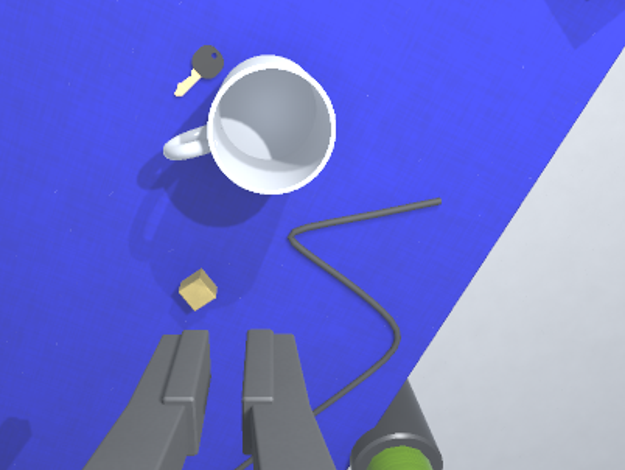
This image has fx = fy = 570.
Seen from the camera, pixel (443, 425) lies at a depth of 1.58 m.
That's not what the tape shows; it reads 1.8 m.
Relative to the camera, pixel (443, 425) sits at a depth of 1.8 m.
